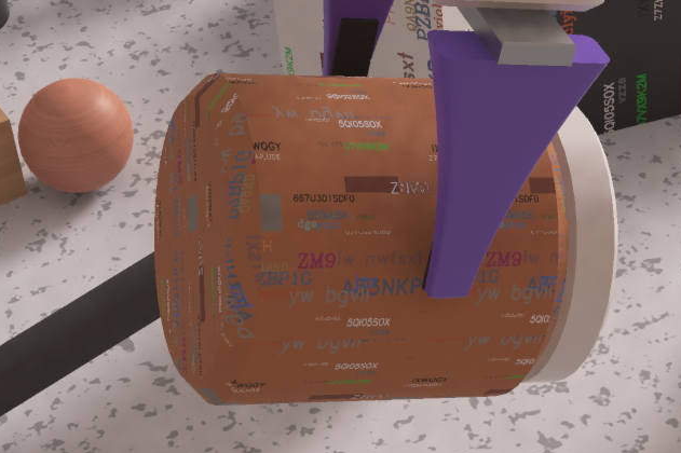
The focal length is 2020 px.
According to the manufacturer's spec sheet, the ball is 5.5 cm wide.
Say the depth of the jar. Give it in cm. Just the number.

50.1

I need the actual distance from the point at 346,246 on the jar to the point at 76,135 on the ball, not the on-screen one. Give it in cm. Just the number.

48.5

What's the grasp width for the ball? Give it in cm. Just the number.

5.5

